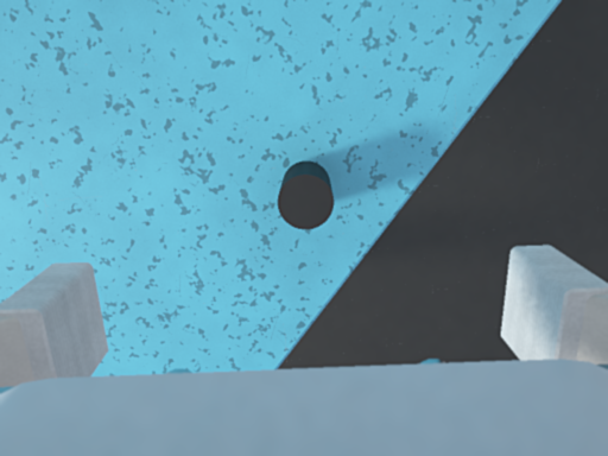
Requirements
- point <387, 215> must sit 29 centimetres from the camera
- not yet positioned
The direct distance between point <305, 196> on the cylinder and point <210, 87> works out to 8.2 centimetres.
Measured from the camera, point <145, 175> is 26.2 centimetres away.
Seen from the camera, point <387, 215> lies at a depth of 26.7 centimetres.
